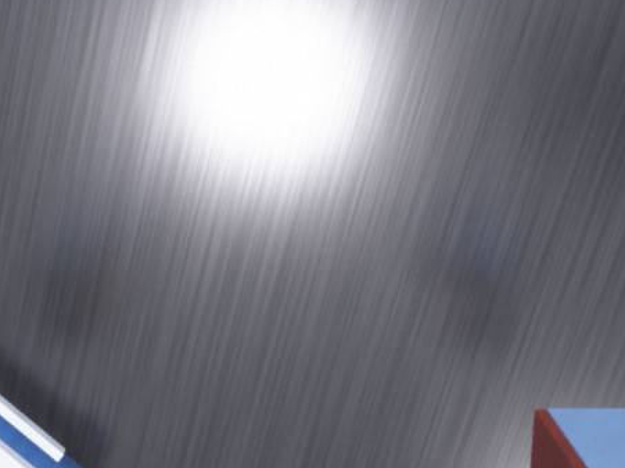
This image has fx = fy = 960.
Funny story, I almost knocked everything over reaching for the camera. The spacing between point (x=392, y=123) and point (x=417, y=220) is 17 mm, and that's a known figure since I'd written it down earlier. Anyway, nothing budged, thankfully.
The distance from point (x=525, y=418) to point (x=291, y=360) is 43 mm.
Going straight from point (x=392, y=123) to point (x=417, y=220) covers 17 mm.
